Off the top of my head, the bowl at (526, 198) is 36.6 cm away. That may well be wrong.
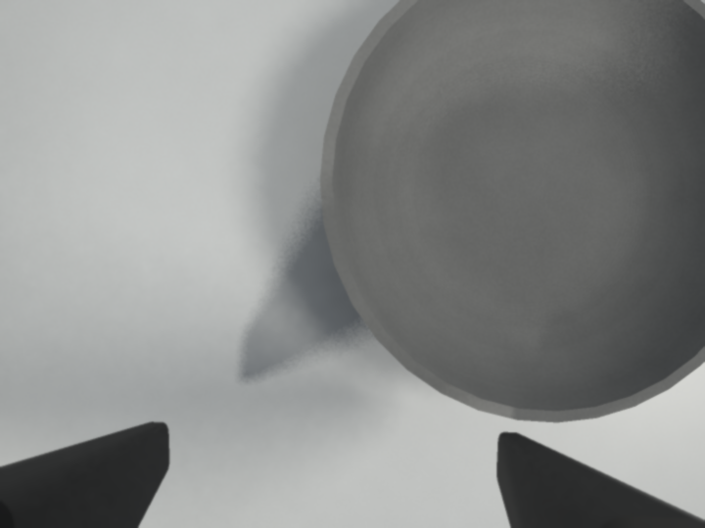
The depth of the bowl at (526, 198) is 17.1 cm.
